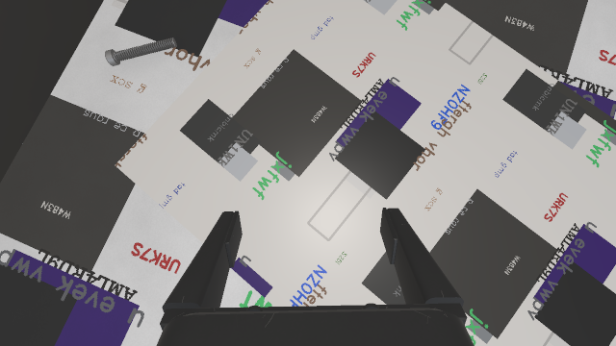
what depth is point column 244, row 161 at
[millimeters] About 188 millimetres.
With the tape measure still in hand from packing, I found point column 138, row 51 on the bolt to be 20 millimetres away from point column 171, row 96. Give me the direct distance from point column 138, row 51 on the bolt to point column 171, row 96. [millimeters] 20 millimetres.
